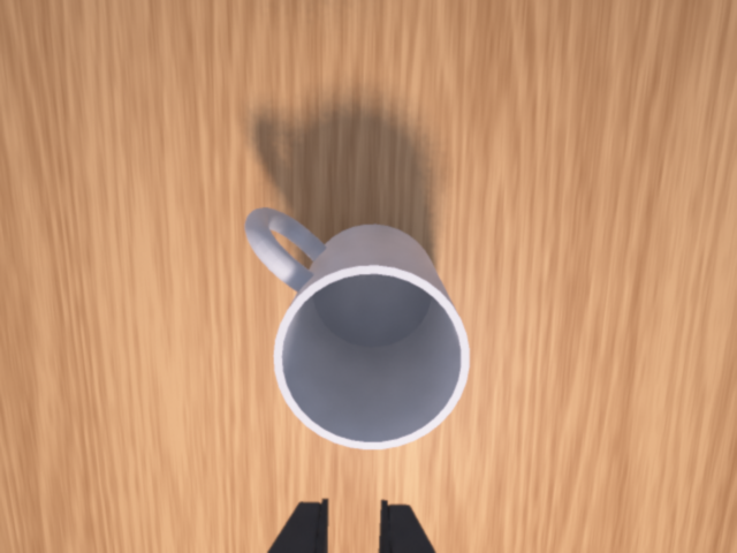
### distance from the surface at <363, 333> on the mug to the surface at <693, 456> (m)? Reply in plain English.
0.216 m or so.

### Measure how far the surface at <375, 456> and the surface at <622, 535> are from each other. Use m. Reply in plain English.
About 0.165 m apart.

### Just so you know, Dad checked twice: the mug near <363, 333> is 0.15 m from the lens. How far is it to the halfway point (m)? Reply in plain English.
Going by the figure you gave, it's 0.075 m.

